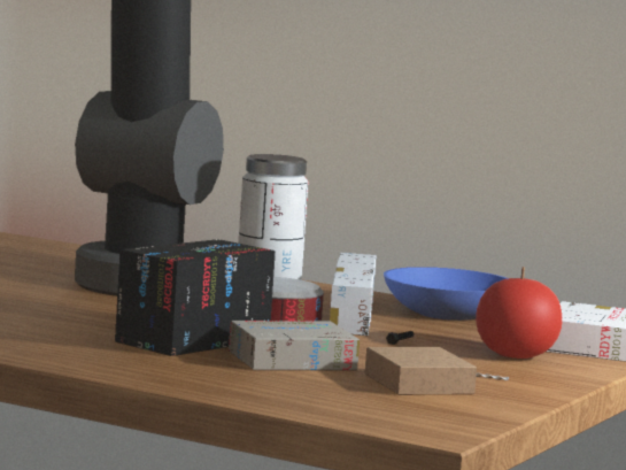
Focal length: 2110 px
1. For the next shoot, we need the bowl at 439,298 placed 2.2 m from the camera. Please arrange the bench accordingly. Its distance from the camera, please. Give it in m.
1.9 m
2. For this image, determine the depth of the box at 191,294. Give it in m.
1.69 m
